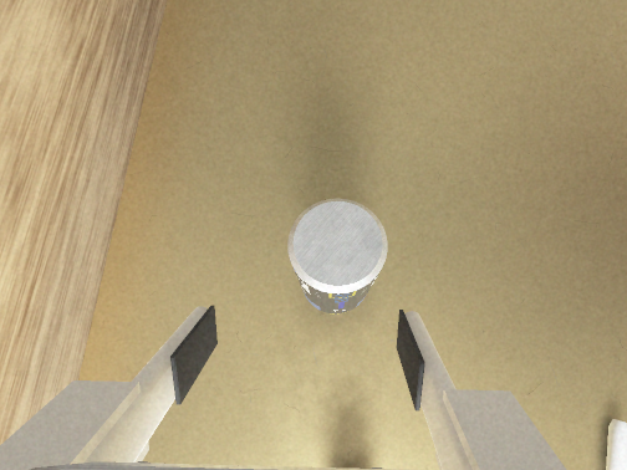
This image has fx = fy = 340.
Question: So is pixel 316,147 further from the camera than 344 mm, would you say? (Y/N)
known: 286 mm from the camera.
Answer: N.

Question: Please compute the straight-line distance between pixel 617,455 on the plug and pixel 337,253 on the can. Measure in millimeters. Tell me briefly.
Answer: 215 mm

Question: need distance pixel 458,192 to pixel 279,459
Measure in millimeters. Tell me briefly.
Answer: Straight line: 228 mm.

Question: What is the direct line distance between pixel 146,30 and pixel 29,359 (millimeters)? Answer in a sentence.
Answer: It comes to 323 mm.

